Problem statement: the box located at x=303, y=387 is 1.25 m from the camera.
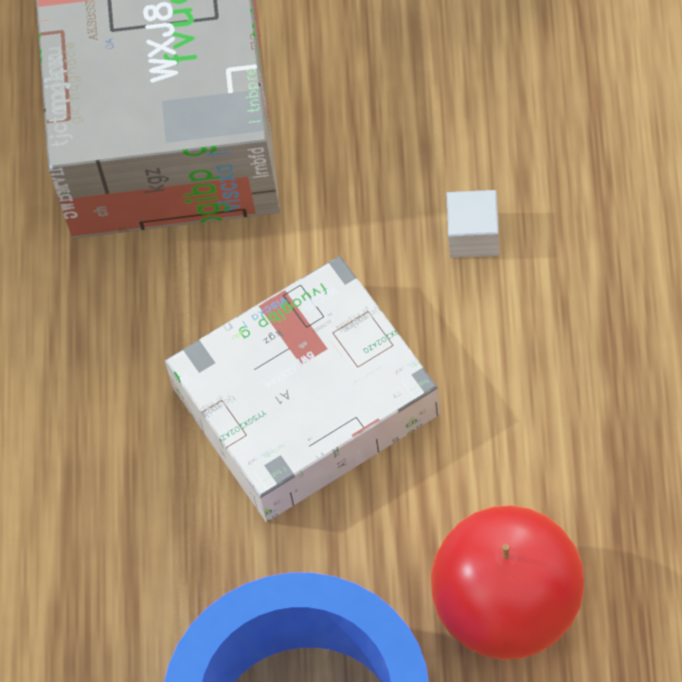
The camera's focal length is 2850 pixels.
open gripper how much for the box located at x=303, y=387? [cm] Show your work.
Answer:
Distance from the camera ≈ 125.0 cm (your figure)
Edges: (211, 444), (394, 329)
Apparent span = √((394 - 211)² + (444 - 329)²) = 216 px
Actual span = distance from the camera · apparent span / focal length = 125.0 · 216 / 2850 = 9.5 cm
